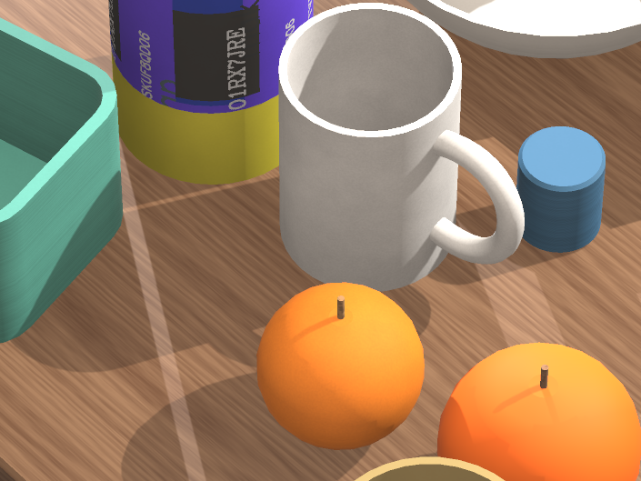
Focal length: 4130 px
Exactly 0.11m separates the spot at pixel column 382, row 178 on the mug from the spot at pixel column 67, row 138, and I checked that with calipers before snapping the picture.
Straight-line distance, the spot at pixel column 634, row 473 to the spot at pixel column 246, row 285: 0.15m.
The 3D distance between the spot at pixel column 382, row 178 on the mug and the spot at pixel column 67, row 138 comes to 0.11m.
